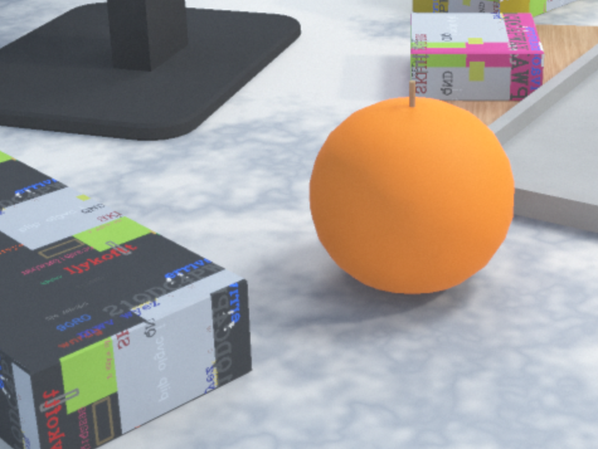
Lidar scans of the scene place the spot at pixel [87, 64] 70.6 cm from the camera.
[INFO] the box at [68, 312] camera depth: 39.2 cm
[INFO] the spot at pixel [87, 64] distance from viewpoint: 70.6 cm
